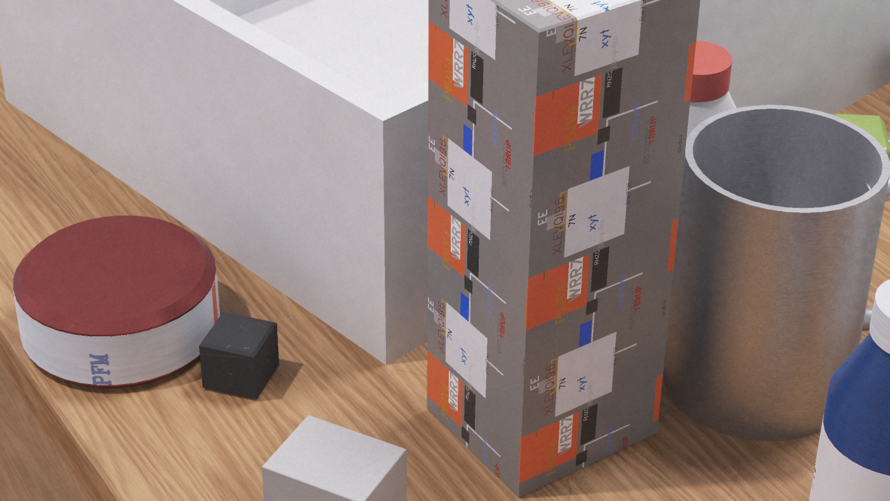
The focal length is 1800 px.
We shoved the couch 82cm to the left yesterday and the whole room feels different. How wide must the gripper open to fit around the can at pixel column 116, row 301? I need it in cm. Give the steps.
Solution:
Depth ≈ 75.1 cm
Endpoints: (17, 310), (217, 292)
Apparent size = √((217 - 17)² + (310 - 292)²) = 201 px
Actual size = depth × apparent size / focal length = 75.1 × 201 / 1800 = 8.4 cm
